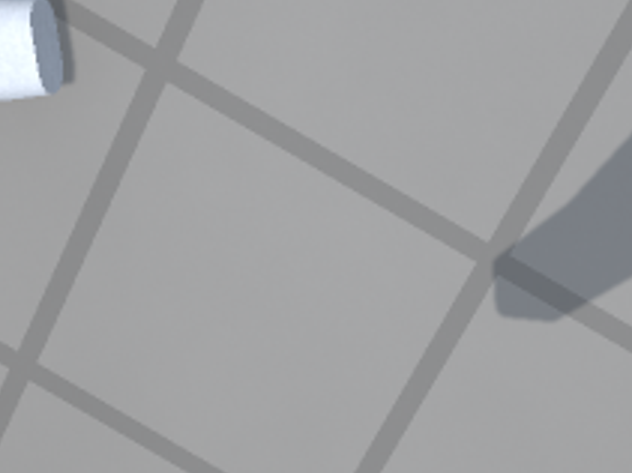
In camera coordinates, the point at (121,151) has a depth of 9.8 in.
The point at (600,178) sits 9.1 in from the camera.
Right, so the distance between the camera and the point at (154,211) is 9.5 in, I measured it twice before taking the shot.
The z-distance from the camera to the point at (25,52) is 9.1 in.
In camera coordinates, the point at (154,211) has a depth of 9.5 in.
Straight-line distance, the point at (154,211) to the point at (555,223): 2.3 in.
